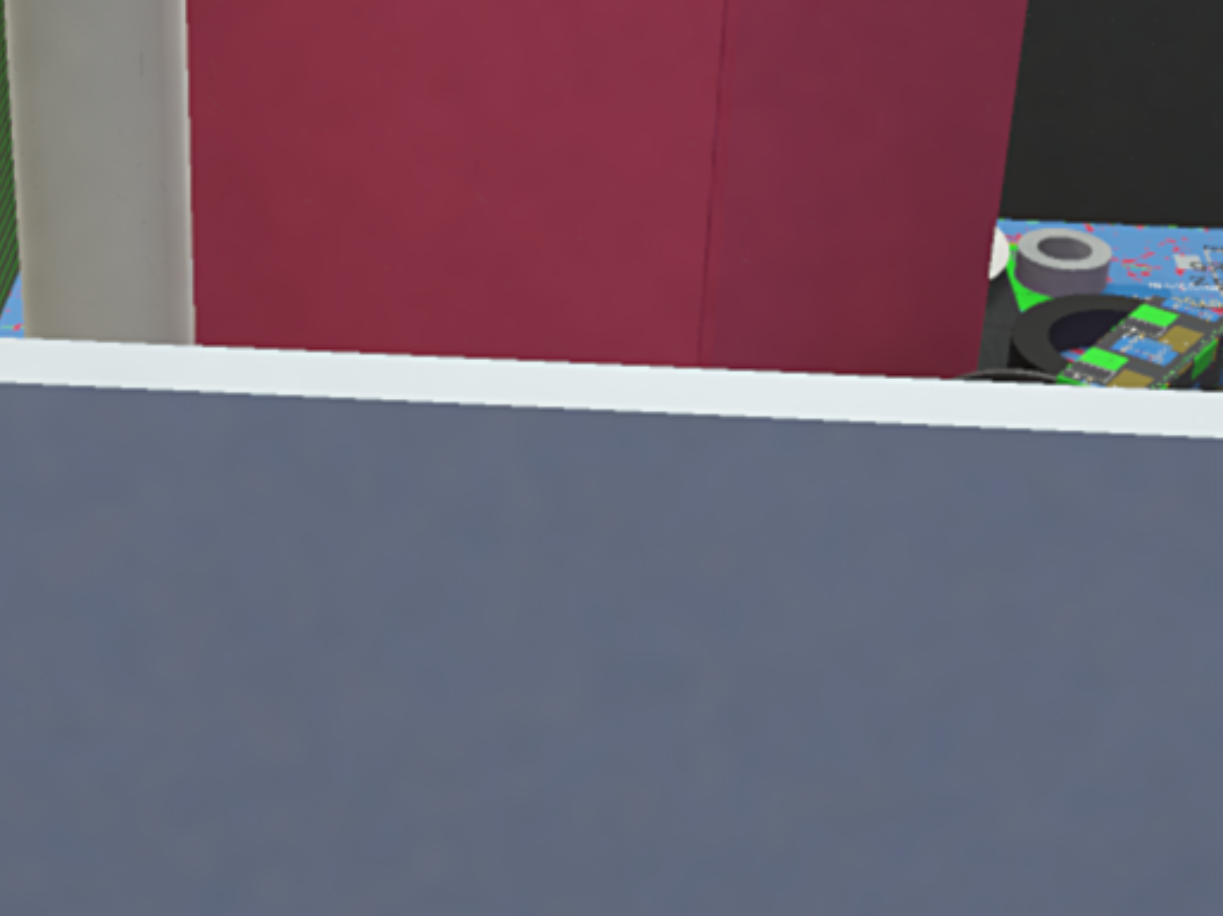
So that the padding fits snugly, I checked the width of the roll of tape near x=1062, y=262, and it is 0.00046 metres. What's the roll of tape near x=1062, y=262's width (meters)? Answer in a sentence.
It looks closer to 0.05 metres, so I'd double-check that 0.00046 metres.

